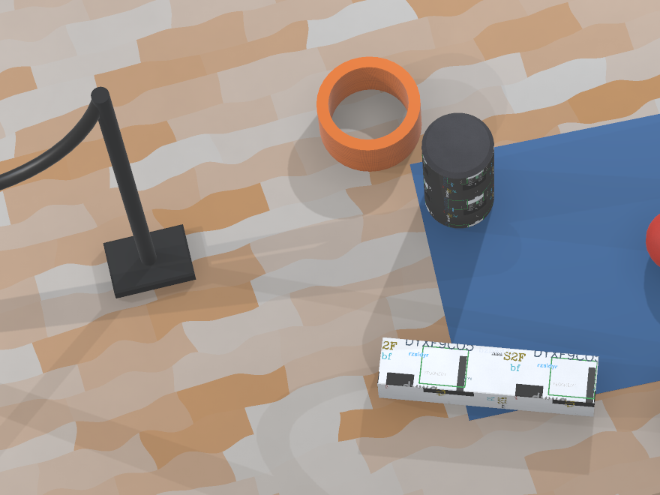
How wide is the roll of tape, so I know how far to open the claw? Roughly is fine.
I'd estimate 0.1 m.
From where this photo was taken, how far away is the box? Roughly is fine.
2.5 m from the camera.
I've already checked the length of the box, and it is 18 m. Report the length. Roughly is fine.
That 18 m doesn't fit this picture. I'd estimate 0.2 m.
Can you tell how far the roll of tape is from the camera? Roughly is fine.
The depth is 2.7 m.
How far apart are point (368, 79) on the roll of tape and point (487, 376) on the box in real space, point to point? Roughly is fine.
I get 0.3 m.
